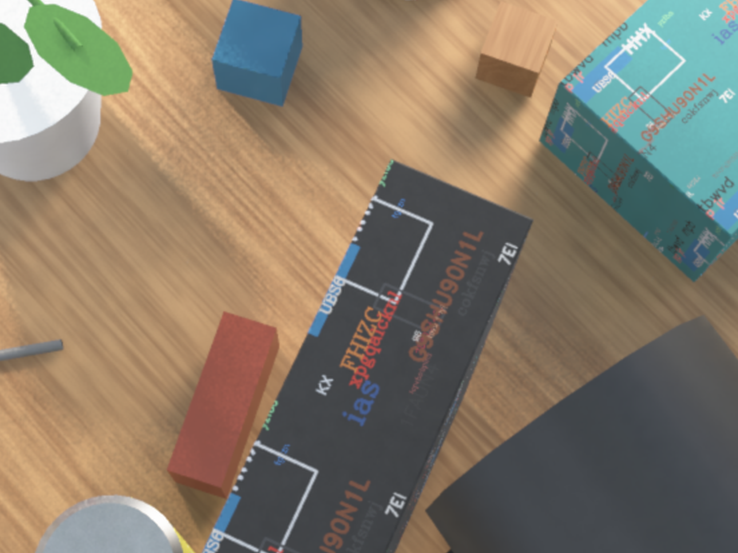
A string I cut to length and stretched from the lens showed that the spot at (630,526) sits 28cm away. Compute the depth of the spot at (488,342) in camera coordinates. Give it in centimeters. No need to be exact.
69cm

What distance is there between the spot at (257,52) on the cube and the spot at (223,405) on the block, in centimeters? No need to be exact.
17cm

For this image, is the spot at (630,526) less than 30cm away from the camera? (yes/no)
yes

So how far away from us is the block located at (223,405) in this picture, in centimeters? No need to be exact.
64cm

